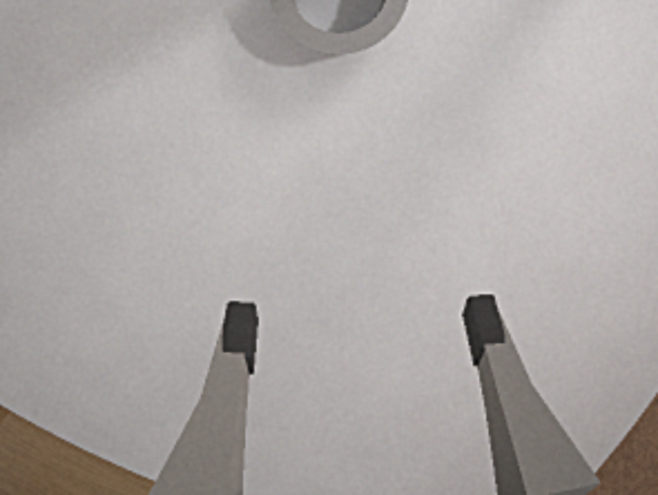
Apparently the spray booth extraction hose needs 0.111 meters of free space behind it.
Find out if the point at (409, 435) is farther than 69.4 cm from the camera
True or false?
false

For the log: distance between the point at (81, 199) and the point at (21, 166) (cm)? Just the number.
7.7

